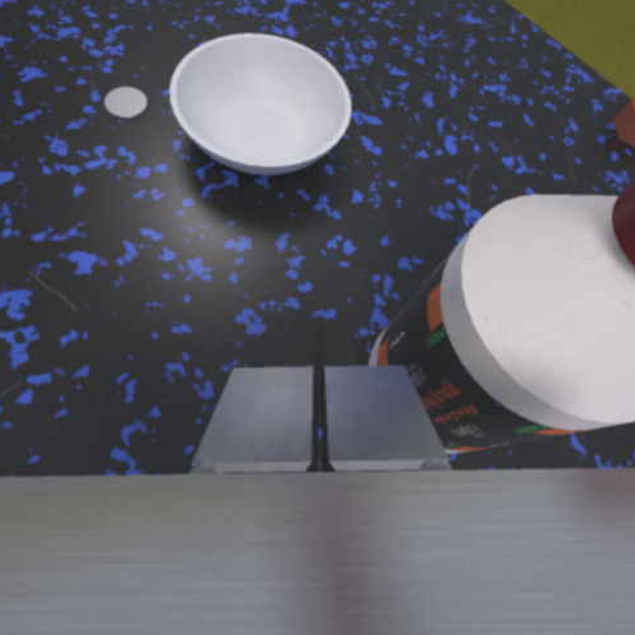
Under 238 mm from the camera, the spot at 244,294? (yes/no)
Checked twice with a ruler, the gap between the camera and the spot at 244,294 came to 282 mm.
No.
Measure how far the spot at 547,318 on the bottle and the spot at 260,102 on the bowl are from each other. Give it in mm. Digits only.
289
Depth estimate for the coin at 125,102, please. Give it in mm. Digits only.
321
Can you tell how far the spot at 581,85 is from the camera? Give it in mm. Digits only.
415
